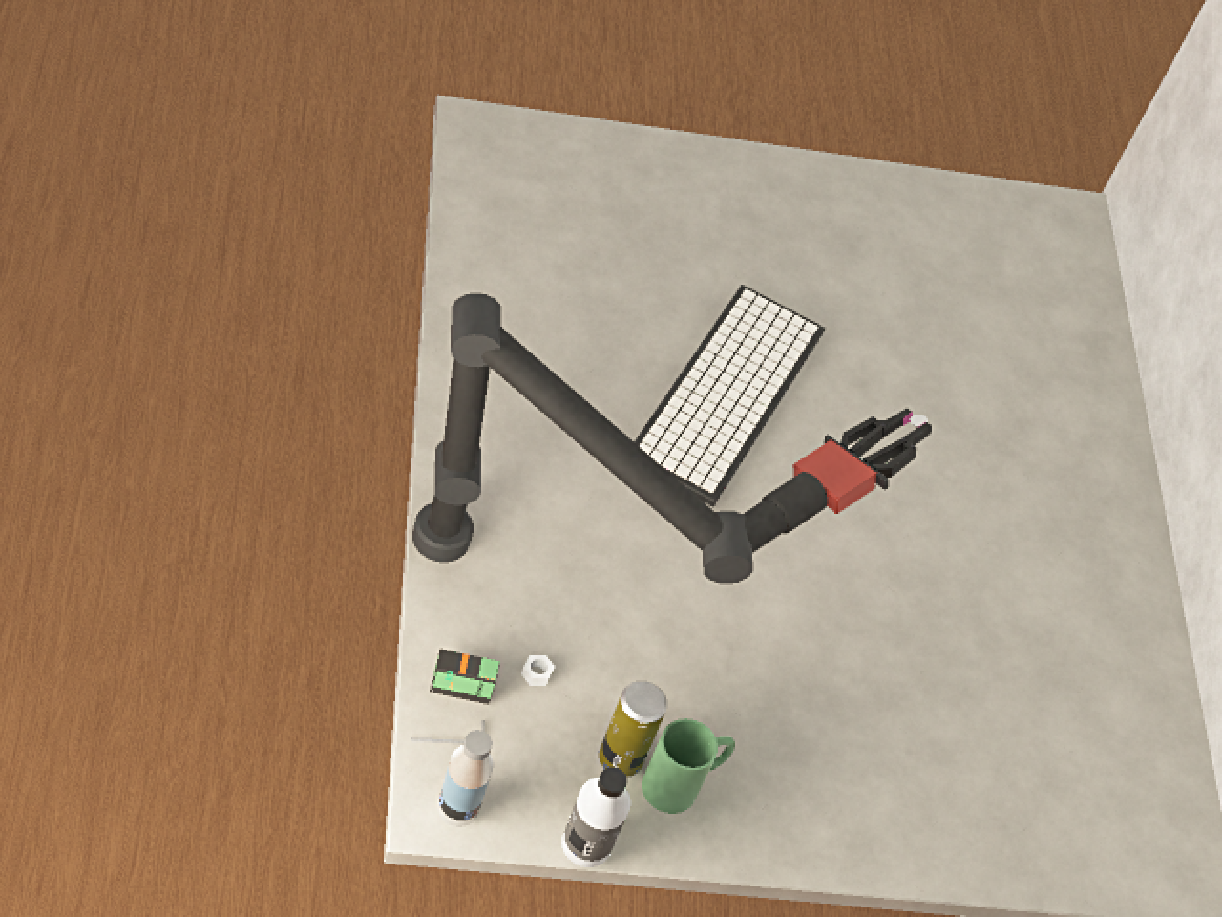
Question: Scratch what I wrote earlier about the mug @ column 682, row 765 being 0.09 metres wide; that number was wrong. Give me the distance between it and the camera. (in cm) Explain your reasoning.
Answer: Physical size ≈ 6.6 cm
Opposite edges: (653, 752), (706, 779)
Size in pixels = √((706 − 653)² + (779 − 752)²) = 59 px
Focal length ≈ 2240 px
Depth = focal length × physical size / size in pixels = 2240 × 6.6 / 59 = 250.6 cm
